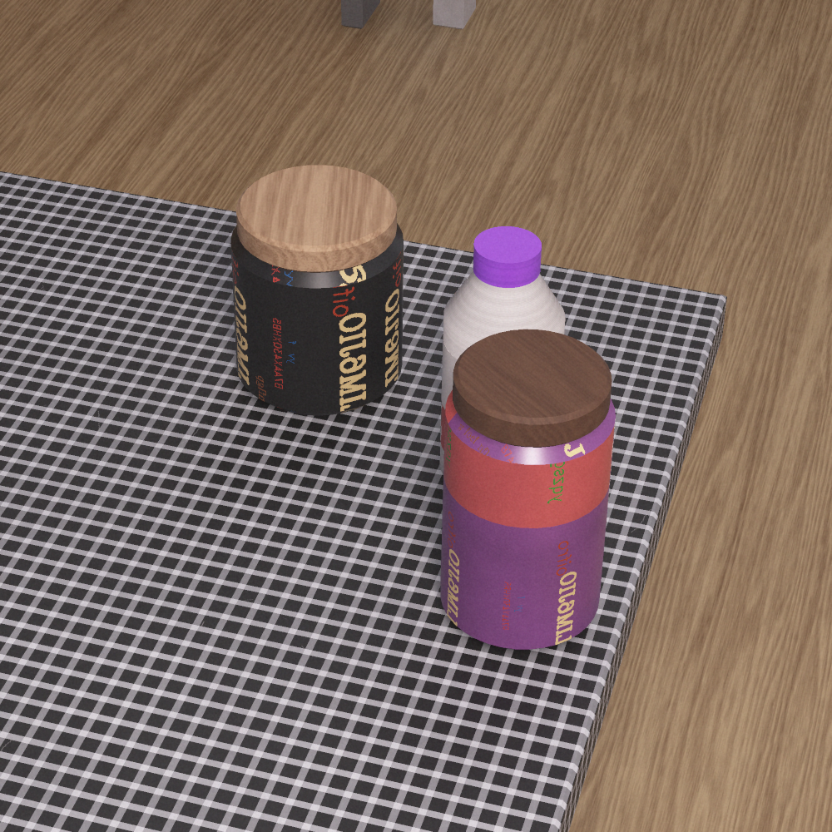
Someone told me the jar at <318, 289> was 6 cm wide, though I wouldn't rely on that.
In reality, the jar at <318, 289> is 8 cm wide.
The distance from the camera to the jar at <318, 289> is 99 cm.
